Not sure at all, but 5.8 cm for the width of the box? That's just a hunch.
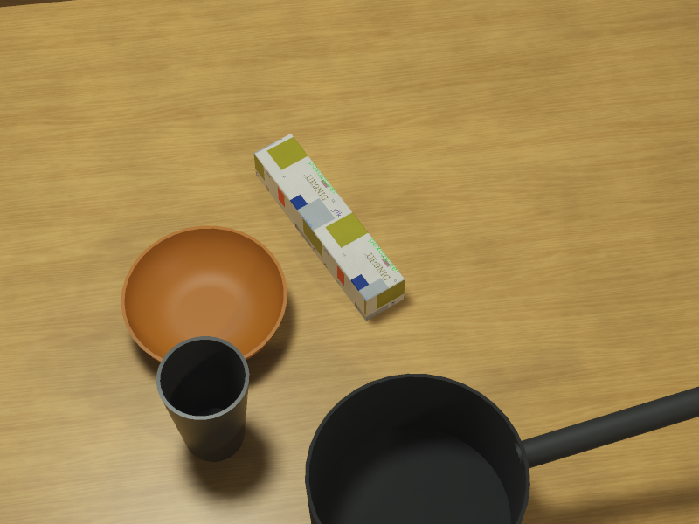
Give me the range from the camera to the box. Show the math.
Actual size ≈ 5.0 cm
Opposite edges: (306, 242), (350, 209)
Size in the image = √((350 - 306)² + (242 - 209)²) = 55 px
Focal length ≈ 1400 px
Distance = focal length · actual size / size in the image = 1400 · 5.0 / 55 = 127.3 cm
